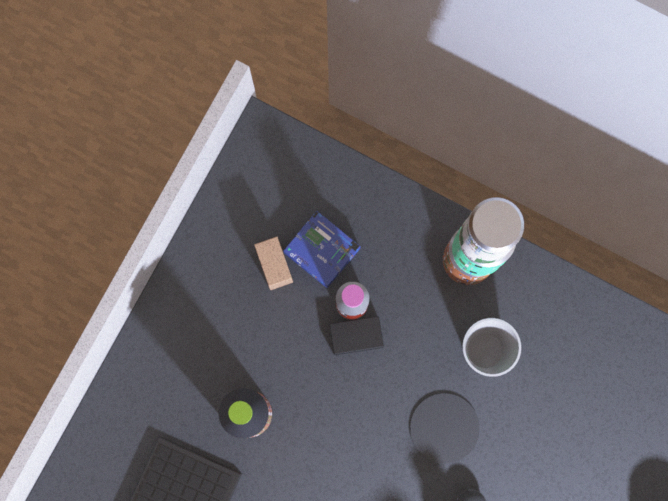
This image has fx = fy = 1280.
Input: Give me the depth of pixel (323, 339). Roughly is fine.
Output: 6 feet
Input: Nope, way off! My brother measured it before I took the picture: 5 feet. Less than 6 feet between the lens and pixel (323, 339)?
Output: yep
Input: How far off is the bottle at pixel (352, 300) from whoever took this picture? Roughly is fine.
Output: 5 feet
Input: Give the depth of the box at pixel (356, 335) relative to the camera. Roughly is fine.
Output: 5 feet
